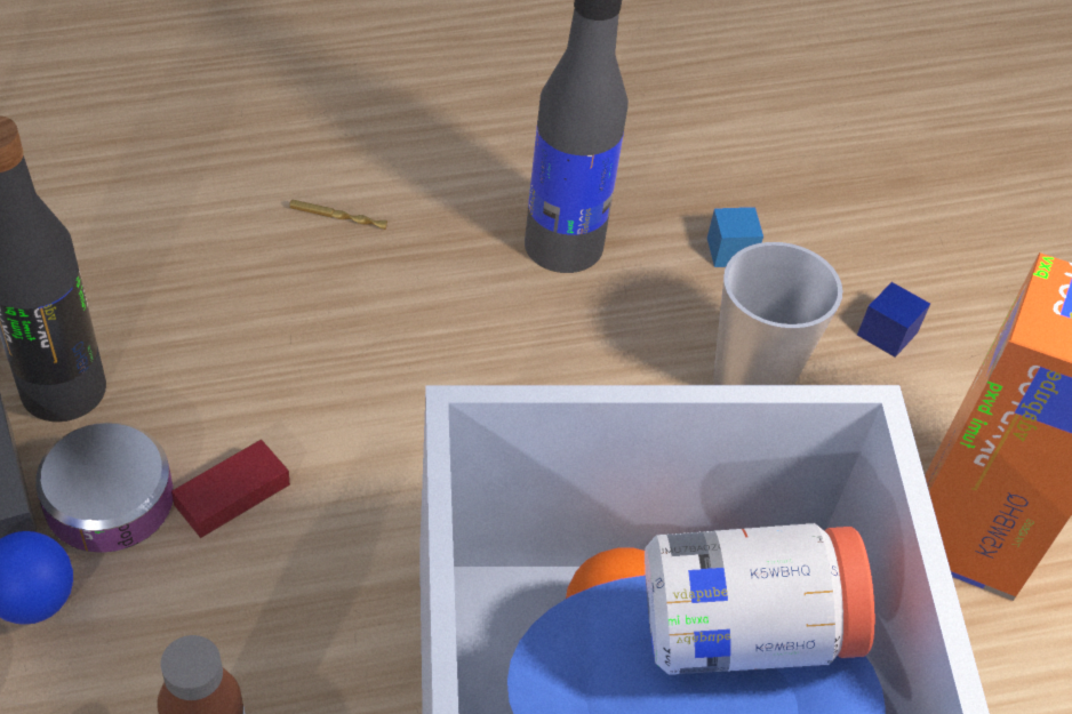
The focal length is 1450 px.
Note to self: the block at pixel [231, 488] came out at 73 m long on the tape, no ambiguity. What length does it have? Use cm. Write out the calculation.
73 m can't be right, so I'll go by the picture.
Distance ~ 93.9 cm
Edge pixels: (183, 516), (278, 459)
Apparent size = sqrt((278 - 183)**2 + (516 - 459)**2) = 111 px
Real size = distance * apparent size / focal length = 93.9 * 111 / 1450 = 7.2 cm
